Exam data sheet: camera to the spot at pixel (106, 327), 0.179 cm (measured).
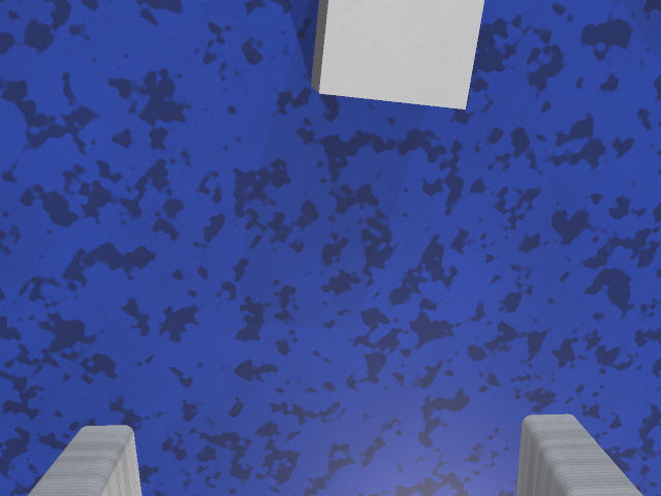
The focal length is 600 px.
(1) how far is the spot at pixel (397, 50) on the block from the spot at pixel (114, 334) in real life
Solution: Somewhere around 0.115 metres.
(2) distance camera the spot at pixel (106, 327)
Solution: That 0.179 cm doesn't fit this picture. I'd estimate 0.179 metres.
